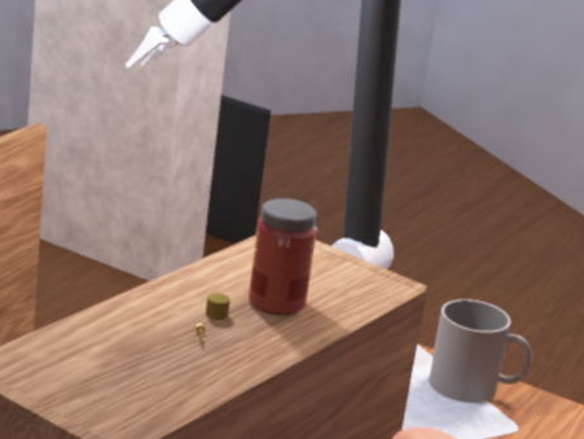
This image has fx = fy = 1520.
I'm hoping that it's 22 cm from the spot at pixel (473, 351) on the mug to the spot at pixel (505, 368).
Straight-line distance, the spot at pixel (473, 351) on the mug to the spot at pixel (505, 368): 198 cm.
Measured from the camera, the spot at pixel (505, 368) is 386 cm away.
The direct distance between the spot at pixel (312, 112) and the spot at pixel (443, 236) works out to 105 cm.
